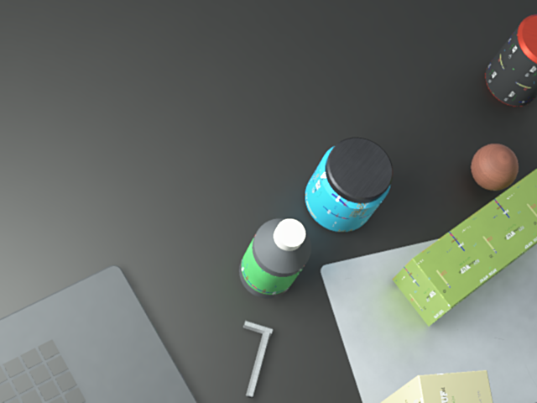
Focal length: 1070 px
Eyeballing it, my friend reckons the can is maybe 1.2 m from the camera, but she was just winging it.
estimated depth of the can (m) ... 1.3
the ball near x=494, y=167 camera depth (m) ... 1.3
